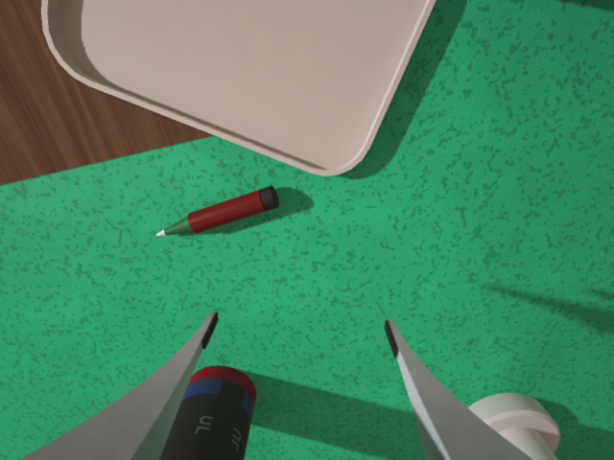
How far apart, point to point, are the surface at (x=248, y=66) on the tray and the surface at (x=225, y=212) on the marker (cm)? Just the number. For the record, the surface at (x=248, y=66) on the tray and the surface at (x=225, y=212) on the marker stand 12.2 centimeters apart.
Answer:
12.2
